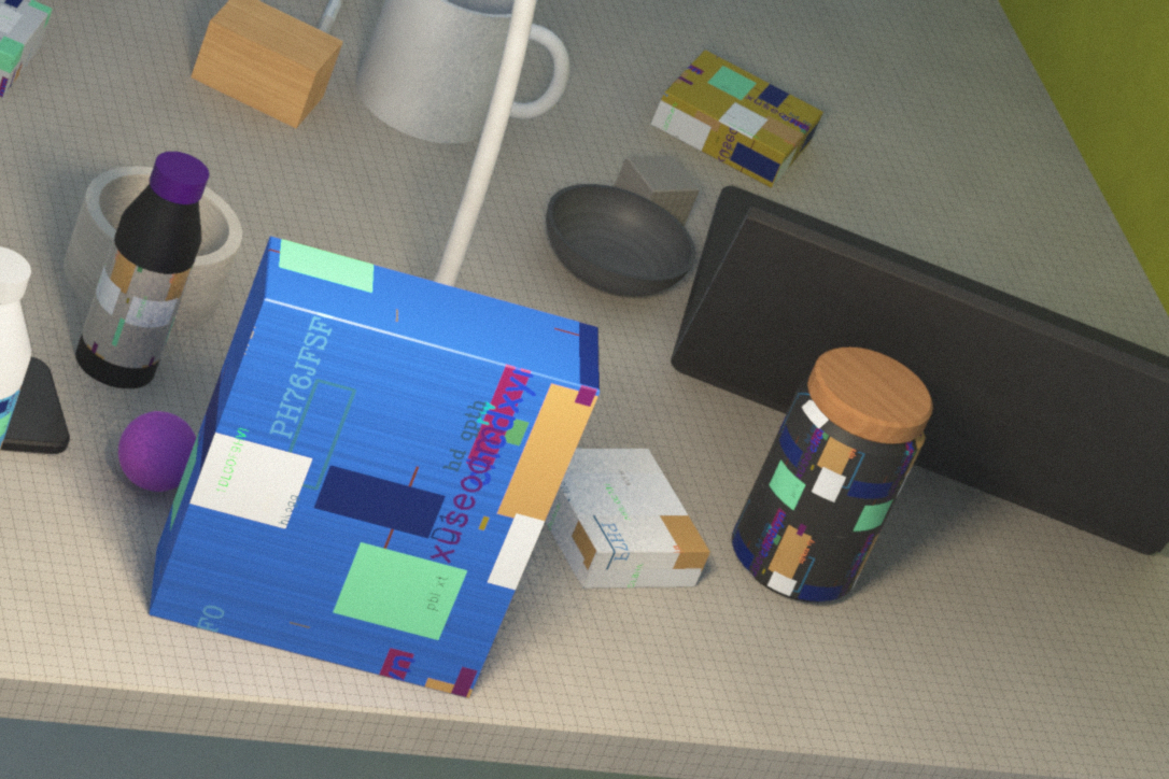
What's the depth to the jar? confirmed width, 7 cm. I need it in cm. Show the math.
True size ≈ 7.0 cm (from the question)
Opposite edges: (772, 446), (892, 504)
Apparent size = √((892 − 772)² + (504 − 446)²) = 133 px
Focal length ≈ 4390 px
Depth = focal length × true size / apparent size = 4390 × 7.0 / 133 = 231.1 cm
